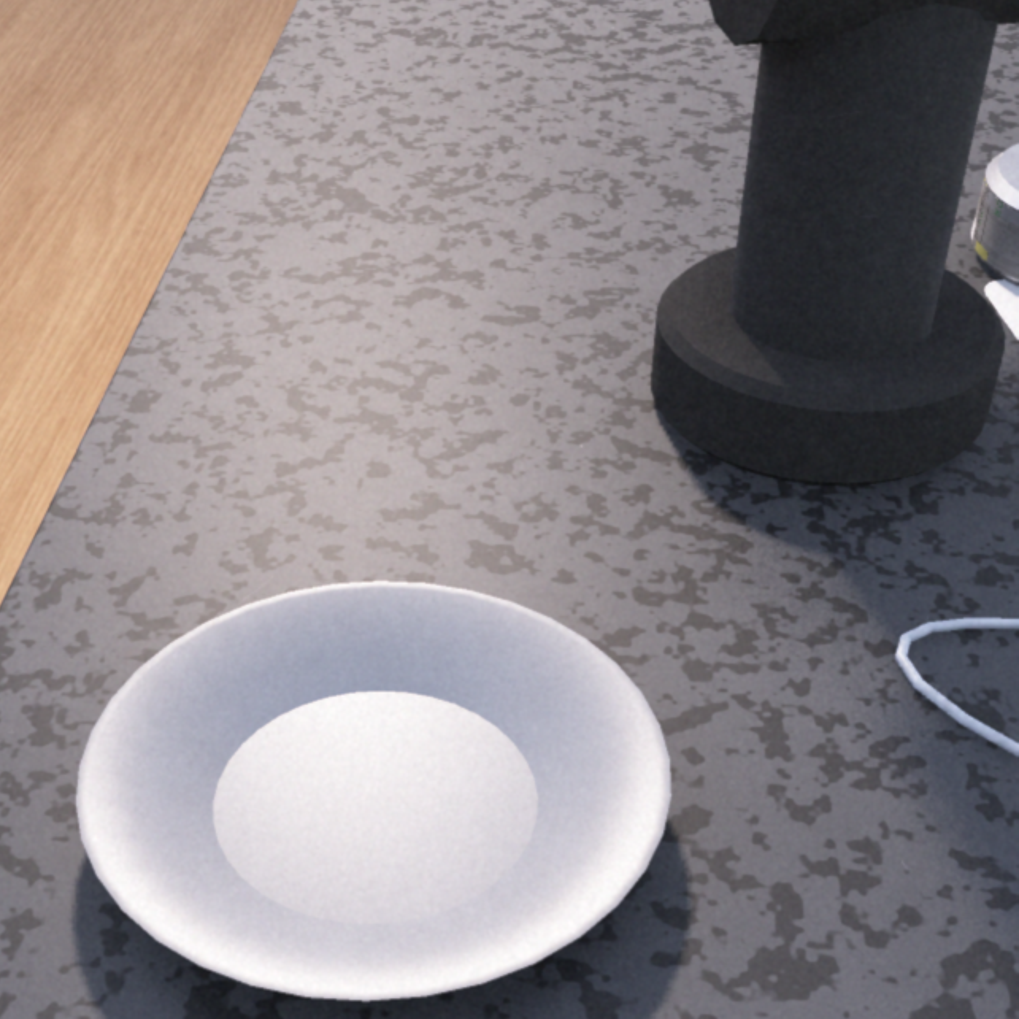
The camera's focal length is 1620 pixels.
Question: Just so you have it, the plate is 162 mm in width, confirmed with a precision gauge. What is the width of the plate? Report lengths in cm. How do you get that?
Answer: Actual size ≈ 16.2 cm (given)
Answer: 16.2 cm
